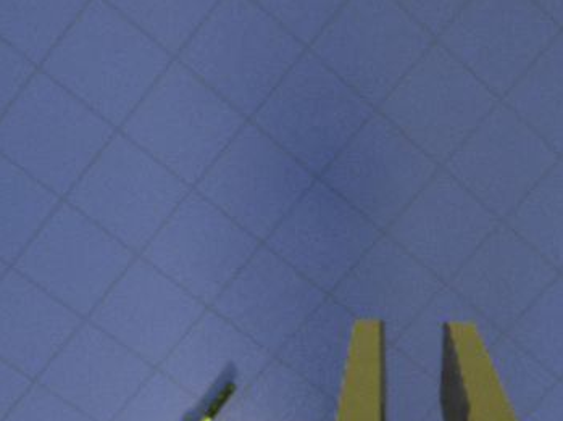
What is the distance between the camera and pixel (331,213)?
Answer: approximately 28.6 centimeters
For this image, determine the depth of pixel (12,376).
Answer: approximately 30.2 centimeters
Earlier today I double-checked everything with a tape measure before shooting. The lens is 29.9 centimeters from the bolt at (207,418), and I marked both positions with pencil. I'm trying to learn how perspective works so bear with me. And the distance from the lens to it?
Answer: 29.9 centimeters
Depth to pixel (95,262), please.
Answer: approximately 29.2 centimeters
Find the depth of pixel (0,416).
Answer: approximately 30.6 centimeters
